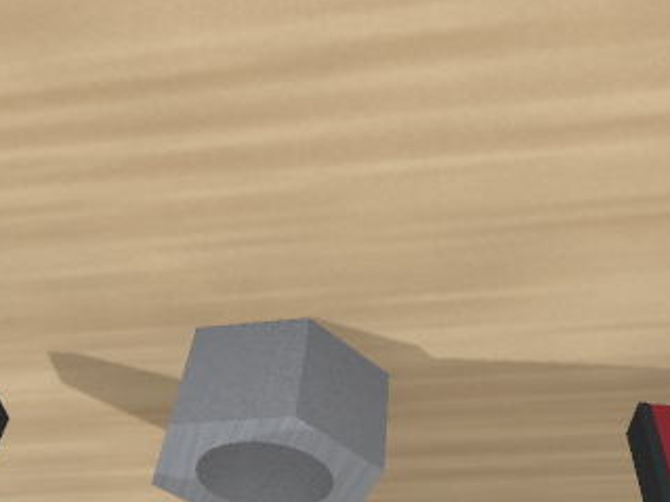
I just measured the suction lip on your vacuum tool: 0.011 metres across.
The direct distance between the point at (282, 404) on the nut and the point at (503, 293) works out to 0.04 metres.
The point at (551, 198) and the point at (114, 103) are 0.06 metres apart.
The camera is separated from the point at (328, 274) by 0.11 metres.
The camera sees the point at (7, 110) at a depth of 0.1 metres.
